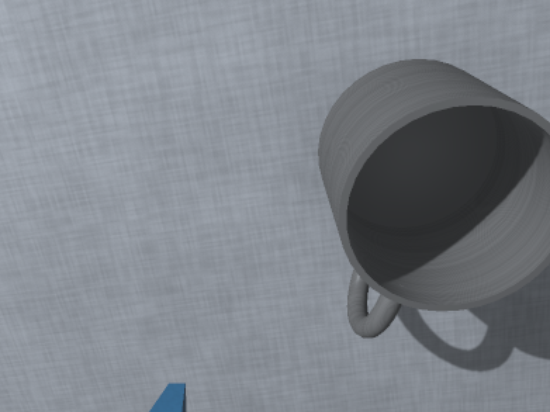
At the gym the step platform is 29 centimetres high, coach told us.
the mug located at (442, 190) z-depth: 29.9 centimetres
